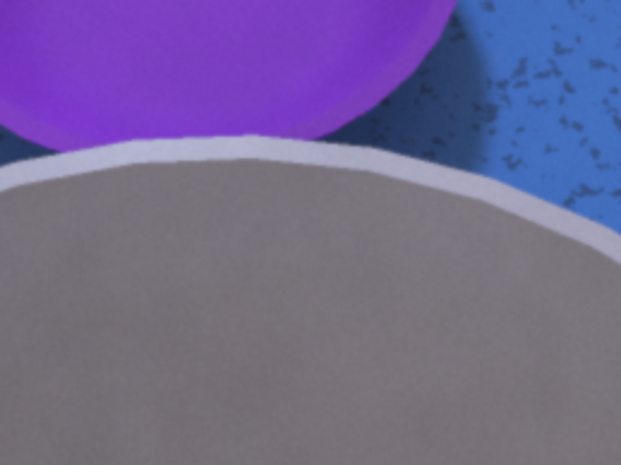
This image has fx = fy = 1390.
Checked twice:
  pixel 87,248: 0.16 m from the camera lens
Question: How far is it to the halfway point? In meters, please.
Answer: 0.08

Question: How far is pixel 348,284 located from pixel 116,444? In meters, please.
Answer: 0.034

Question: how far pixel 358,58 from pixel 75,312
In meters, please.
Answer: 0.063

